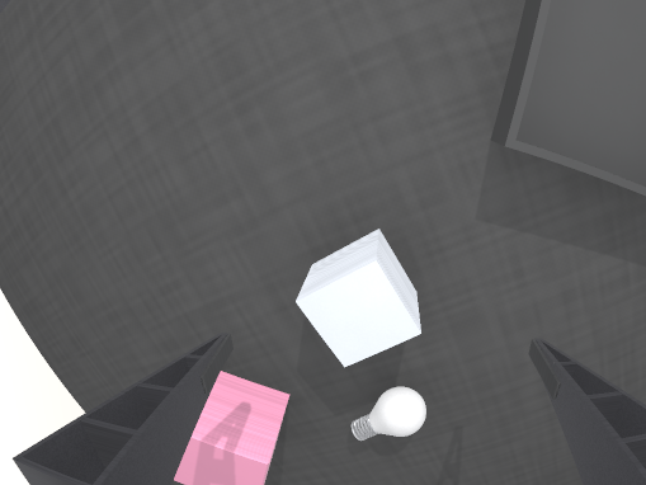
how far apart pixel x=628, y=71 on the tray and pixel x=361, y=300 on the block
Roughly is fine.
6 inches.
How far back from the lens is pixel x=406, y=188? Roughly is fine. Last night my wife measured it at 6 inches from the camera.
6 inches.
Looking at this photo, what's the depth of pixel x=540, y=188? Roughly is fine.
6 inches.
